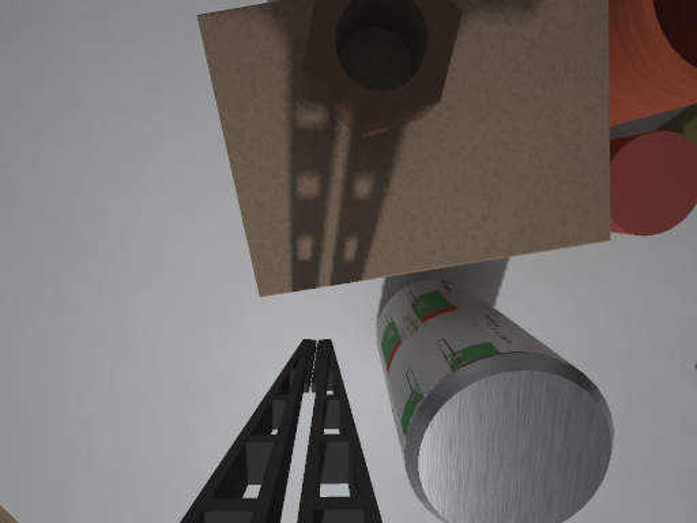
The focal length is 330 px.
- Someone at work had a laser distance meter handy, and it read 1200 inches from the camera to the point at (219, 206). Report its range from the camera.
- It looks closer to 8 inches, so I'd double-check that 1200 inches.
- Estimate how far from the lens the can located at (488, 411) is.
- 4 inches
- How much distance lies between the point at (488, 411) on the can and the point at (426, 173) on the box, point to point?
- 3 inches
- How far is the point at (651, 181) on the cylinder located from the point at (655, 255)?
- 3 inches
